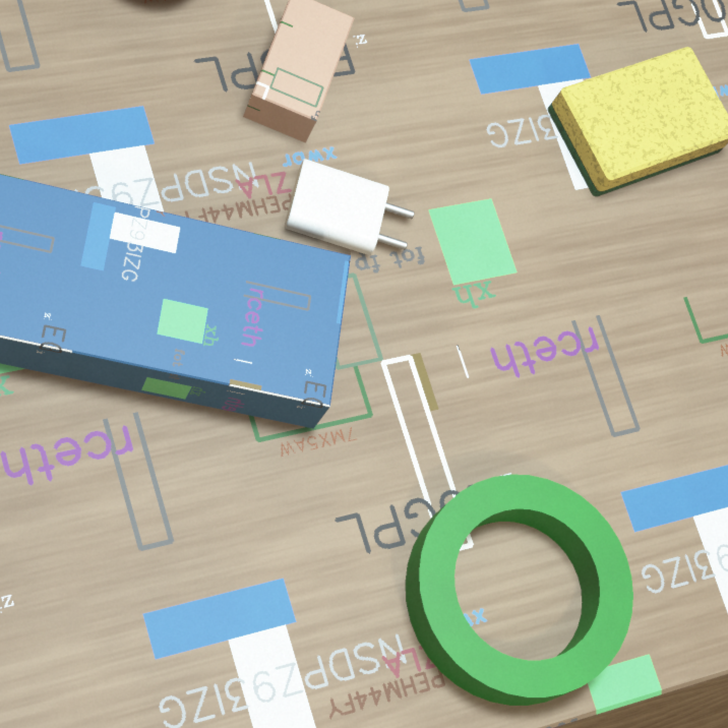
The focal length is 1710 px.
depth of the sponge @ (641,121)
948 millimeters
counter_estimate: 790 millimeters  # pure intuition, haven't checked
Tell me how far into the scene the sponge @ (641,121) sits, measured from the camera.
948 millimeters
